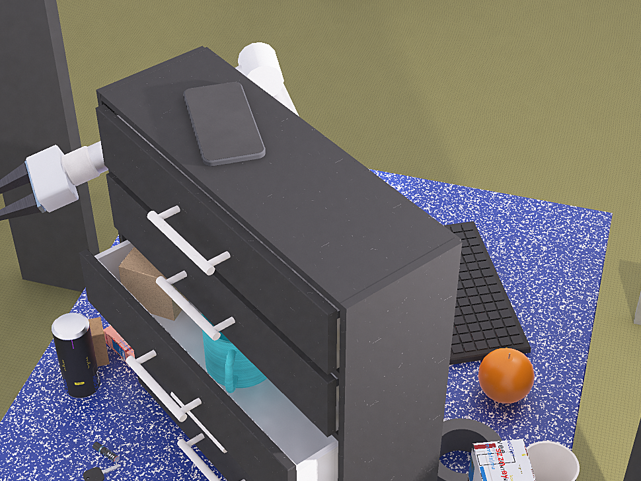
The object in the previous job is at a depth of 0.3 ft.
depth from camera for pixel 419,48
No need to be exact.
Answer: Approximately 13 ft.
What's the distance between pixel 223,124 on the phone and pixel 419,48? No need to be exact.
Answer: Approximately 9 ft.
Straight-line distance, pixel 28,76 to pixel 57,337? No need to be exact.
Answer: Approximately 4 ft.
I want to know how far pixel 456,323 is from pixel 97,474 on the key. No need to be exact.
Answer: Approximately 2 ft.
